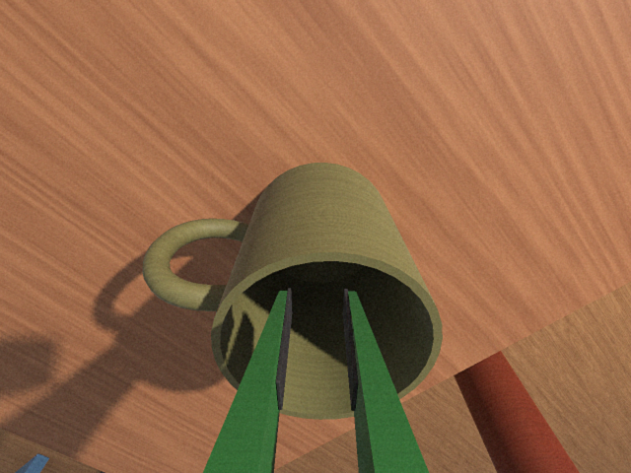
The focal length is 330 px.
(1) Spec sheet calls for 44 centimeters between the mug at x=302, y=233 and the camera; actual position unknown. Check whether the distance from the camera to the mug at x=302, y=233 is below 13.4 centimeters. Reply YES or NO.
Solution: YES.
